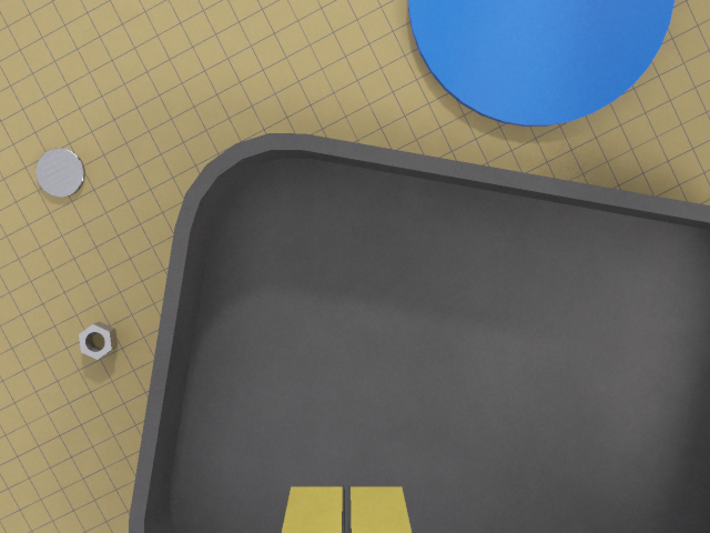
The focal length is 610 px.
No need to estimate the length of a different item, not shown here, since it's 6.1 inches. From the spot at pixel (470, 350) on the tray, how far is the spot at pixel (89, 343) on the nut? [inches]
Approximately 6.2 inches.
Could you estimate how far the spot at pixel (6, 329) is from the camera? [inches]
Approximately 10 inches.
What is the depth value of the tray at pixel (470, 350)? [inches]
Approximately 9.9 inches.
